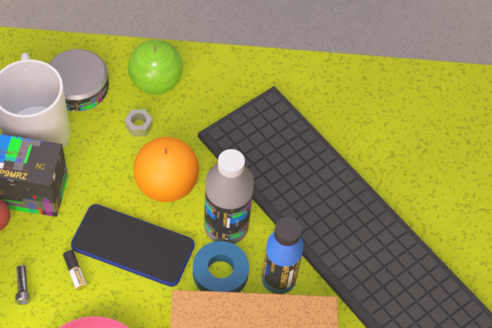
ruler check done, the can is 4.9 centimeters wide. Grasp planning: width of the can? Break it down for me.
Physical size = 4.9 cm (from the question)
There's nothing to calculate: the width is 4.9 cm.
